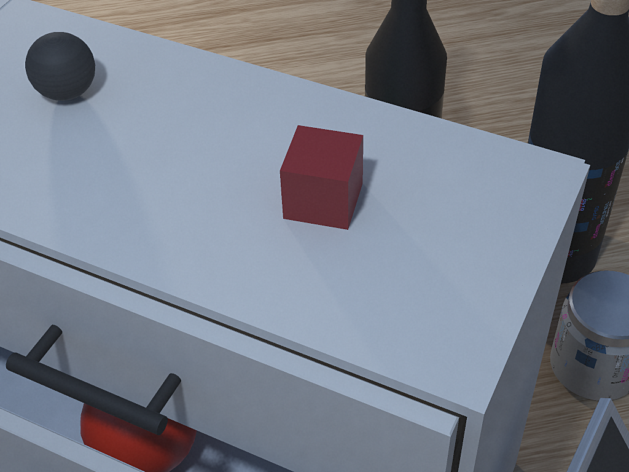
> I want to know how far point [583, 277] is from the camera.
0.859 metres, roughly.
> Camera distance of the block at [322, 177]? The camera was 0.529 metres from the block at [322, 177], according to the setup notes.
That's given as 0.529 metres.
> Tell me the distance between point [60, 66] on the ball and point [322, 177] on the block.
0.19 metres
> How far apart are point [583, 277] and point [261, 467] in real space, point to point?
It comes to 0.336 metres.
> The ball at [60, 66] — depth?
0.604 metres from the camera.
